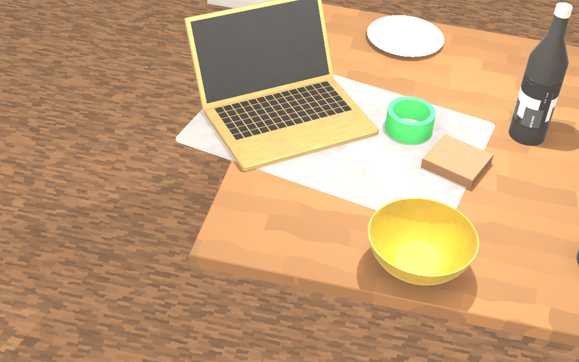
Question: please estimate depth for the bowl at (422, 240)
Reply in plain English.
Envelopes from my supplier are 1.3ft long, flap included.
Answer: Its depth is about 5.1ft.

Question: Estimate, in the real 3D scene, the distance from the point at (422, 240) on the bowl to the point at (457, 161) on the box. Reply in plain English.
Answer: approx 0.7ft

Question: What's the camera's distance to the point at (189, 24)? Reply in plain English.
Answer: It's about 5.8ft away.

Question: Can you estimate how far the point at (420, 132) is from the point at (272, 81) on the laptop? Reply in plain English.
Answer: It comes to 1.1ft.

